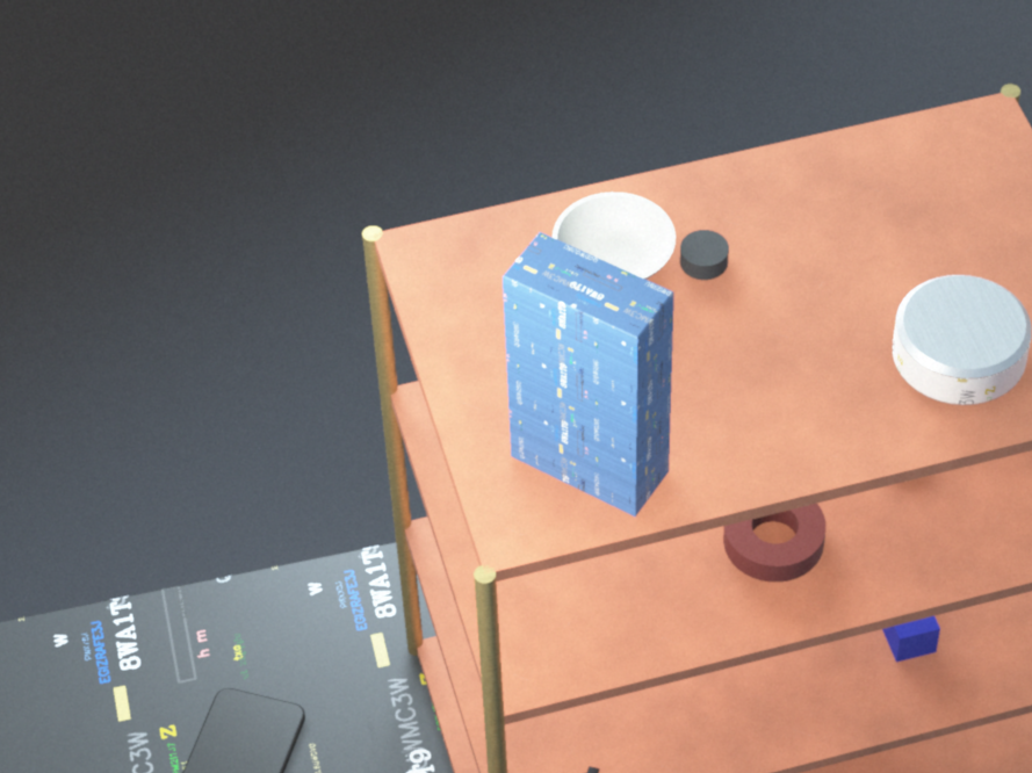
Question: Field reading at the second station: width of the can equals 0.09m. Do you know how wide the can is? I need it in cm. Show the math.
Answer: Actual size = 9.0 cm (given)
Answer: 9.0 cm
